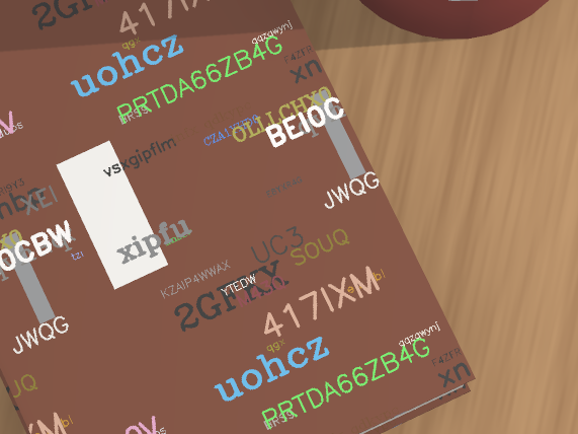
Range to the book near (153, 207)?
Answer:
Approx. 0.804 metres
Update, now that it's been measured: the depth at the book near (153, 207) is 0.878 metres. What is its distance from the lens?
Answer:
0.878 metres
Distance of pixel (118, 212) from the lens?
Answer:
Approx. 0.878 metres
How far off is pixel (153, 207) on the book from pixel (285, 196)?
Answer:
Approx. 0.04 metres
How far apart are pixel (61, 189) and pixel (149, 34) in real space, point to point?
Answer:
Approx. 0.055 metres
